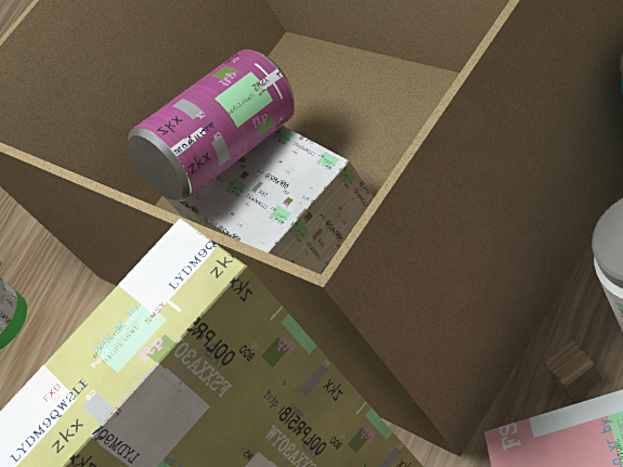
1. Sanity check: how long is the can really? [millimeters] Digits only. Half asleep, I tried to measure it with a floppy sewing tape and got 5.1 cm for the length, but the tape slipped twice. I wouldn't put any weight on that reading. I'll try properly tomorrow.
132
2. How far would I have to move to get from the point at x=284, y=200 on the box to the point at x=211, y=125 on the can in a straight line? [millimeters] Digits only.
80
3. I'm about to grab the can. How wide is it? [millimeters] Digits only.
65
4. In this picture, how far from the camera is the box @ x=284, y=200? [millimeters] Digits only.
849
